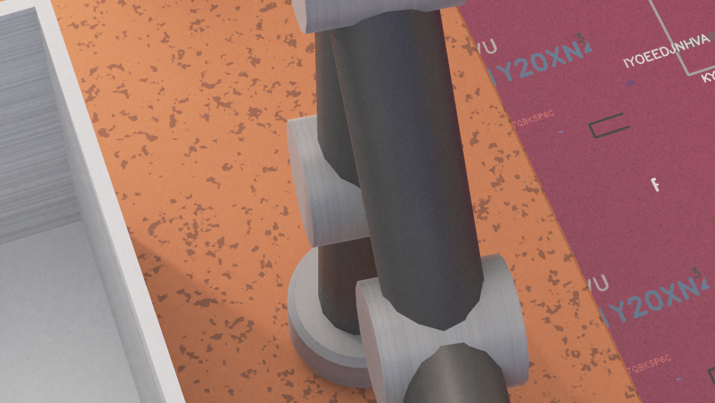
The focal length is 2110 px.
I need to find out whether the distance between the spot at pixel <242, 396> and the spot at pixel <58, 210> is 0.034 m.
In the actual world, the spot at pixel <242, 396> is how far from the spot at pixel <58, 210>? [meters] ~0.143 m
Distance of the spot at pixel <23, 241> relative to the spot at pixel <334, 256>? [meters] It's about 0.214 m.
